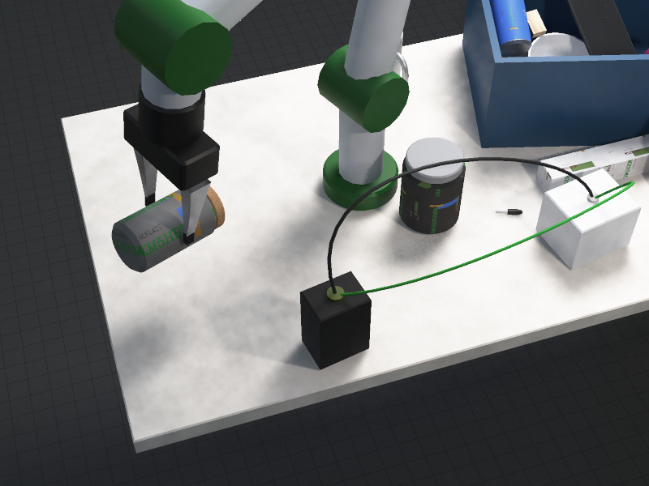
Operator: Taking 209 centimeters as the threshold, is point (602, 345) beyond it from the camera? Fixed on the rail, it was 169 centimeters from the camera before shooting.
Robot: no
